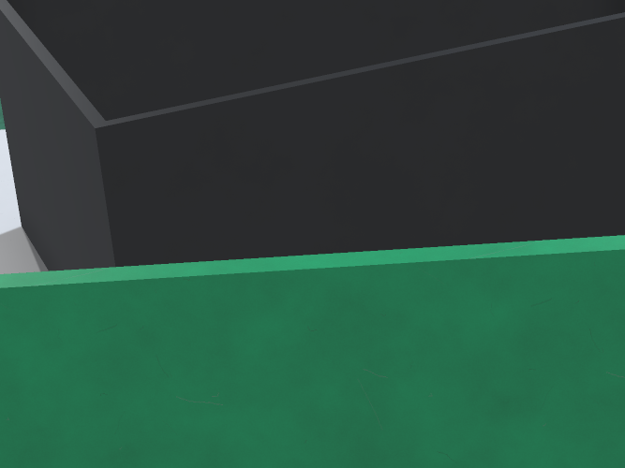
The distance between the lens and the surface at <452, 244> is 1.494 metres.
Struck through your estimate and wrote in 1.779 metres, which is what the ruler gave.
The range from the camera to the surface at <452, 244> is 1.779 metres.
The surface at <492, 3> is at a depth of 2.234 metres.
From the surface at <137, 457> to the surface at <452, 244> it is 0.406 metres.
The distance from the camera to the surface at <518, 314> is 1.427 metres.
